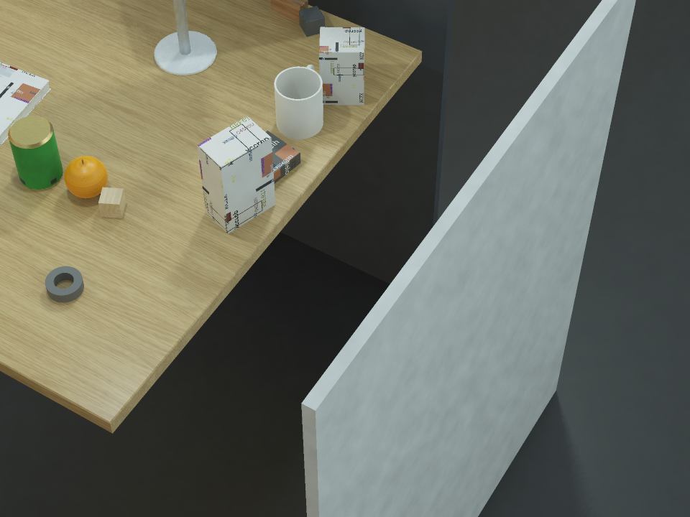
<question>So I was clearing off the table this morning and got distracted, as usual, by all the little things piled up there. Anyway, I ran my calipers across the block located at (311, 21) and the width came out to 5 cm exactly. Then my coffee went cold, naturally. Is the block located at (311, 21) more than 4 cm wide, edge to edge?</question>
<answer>yep</answer>
